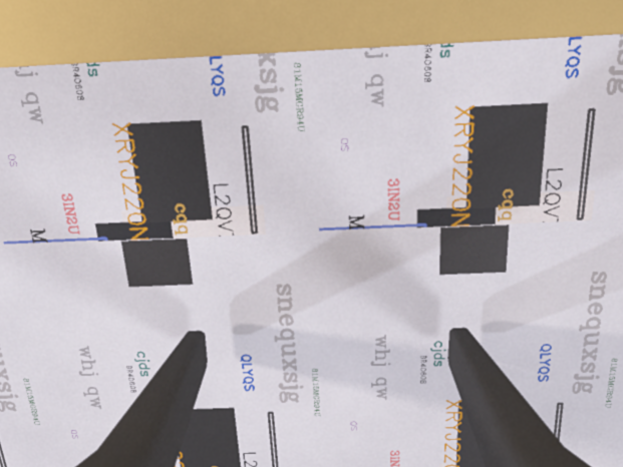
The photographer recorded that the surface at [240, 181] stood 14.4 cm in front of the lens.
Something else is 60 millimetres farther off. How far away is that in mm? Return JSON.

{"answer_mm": 204}

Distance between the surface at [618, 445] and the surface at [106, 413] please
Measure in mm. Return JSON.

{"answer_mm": 146}

